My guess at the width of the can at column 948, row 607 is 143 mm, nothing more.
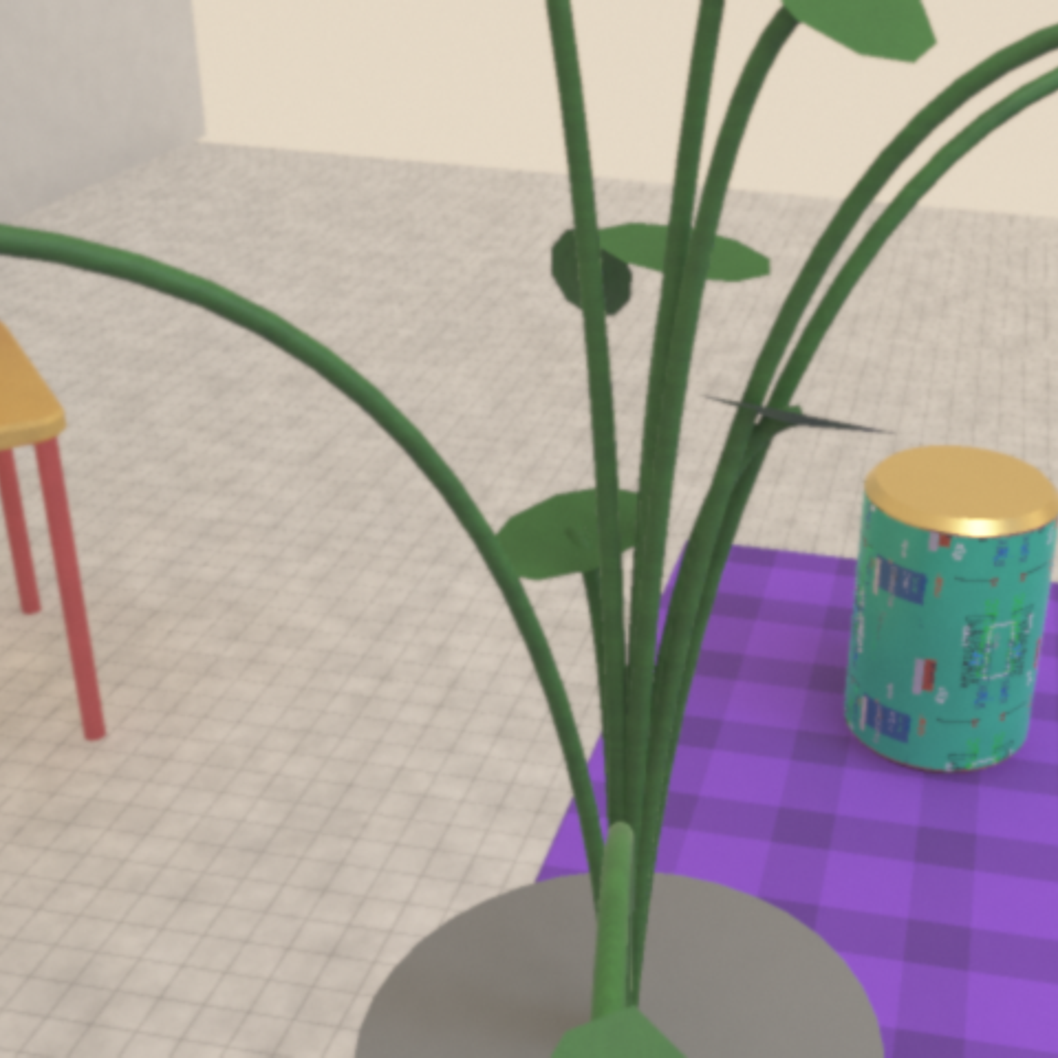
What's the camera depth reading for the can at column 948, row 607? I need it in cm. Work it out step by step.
Actual size ≈ 7.1 cm
Endpoints: (854, 599), (1044, 620)
Size in the image = √((1044 - 854)² + (620 - 599)²) = 191 px
Focal length ≈ 1570 px
Distance from the camera = focal length × actual size / size in the image = 1570 × 7.1 / 191 = 58.4 cm
